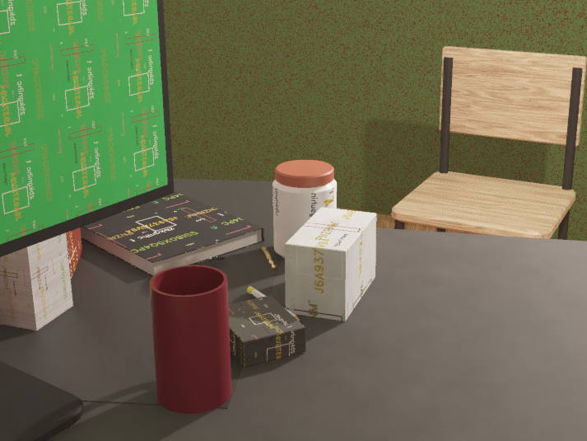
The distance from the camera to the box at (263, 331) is 877 mm.
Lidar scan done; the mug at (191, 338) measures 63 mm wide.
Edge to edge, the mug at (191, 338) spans 63 mm.
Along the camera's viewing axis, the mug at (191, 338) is 740 mm out.
